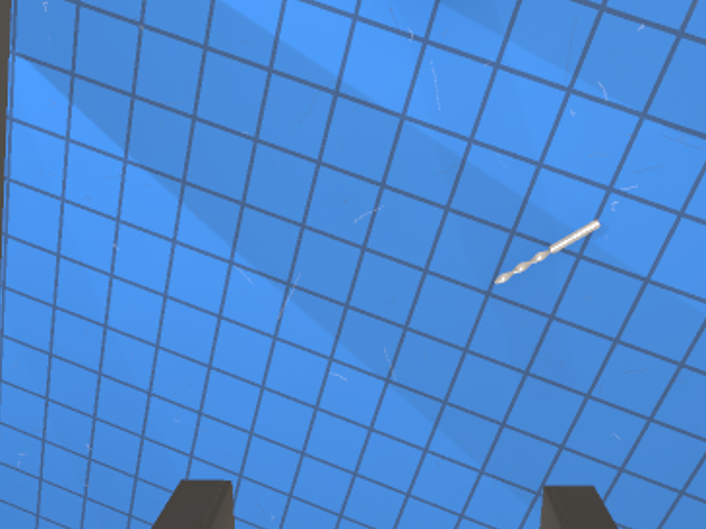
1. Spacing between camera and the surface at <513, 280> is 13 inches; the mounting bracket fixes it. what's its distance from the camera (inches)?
13 inches
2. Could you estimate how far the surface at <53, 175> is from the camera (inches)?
15.2 inches
